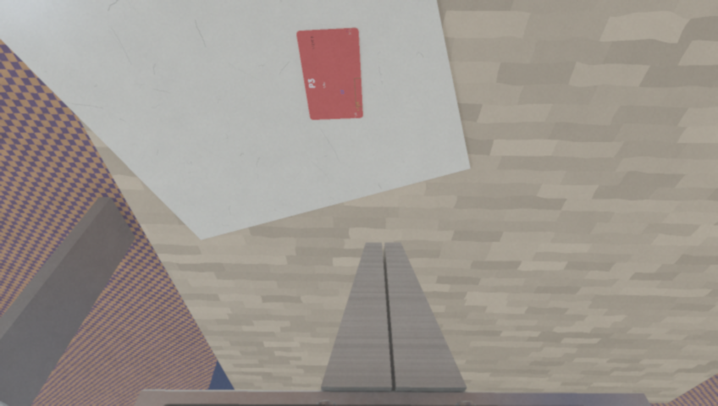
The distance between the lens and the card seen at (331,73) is 33.3 centimeters.
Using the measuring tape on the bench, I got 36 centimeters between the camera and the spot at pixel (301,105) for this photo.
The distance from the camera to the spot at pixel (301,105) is 36 centimeters.
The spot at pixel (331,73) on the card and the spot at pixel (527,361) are 72 centimeters apart.
